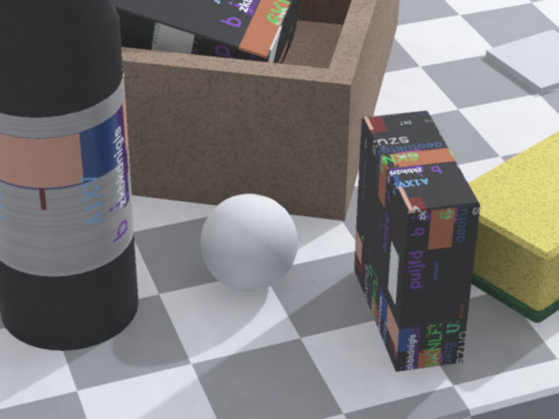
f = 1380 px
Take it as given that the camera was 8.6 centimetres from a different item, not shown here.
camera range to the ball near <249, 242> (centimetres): 58.4
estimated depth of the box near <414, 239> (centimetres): 53
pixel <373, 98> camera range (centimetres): 72.1
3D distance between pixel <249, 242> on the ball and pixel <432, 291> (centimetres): 8.4
